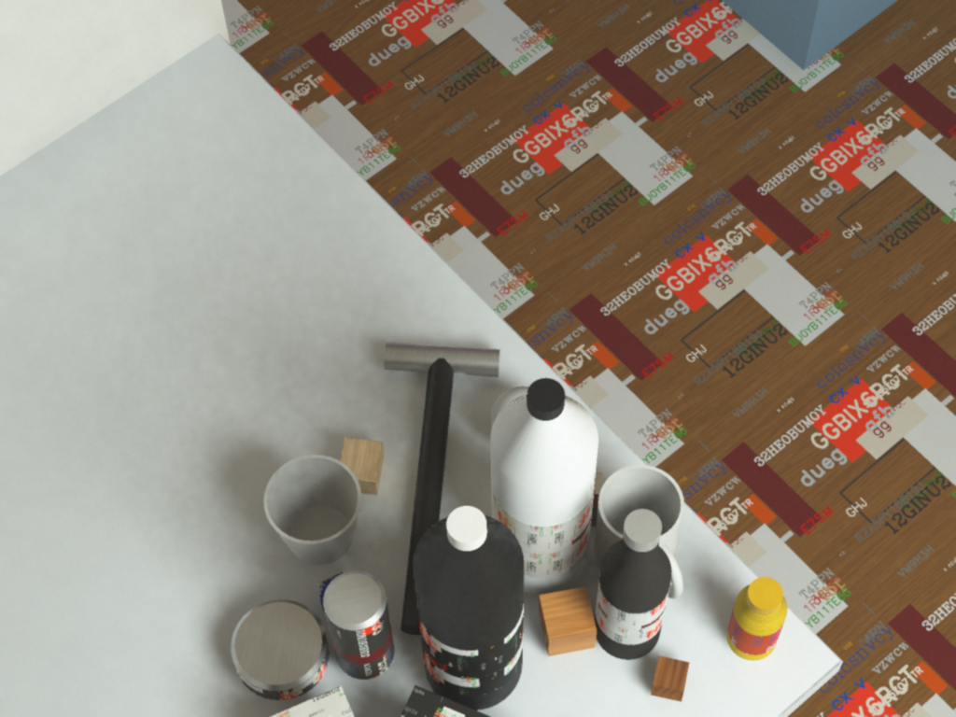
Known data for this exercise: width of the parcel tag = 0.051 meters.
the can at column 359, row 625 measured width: 0.05 meters
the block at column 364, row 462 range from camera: 1.77 meters
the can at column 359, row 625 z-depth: 1.58 meters
